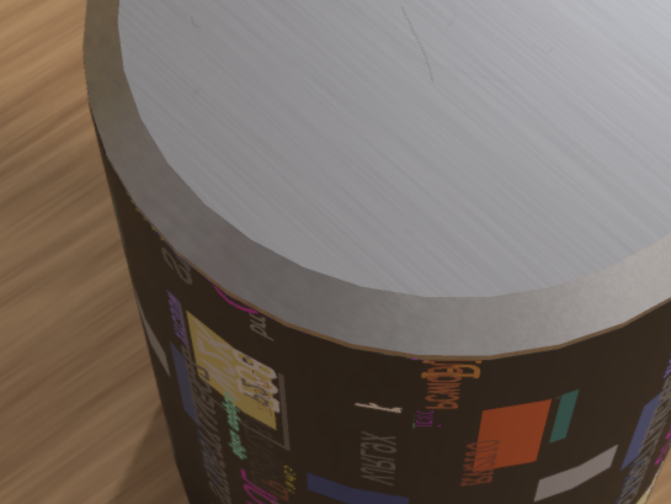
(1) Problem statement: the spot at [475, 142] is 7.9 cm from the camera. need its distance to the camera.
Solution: From what you told me, 7.9 cm.
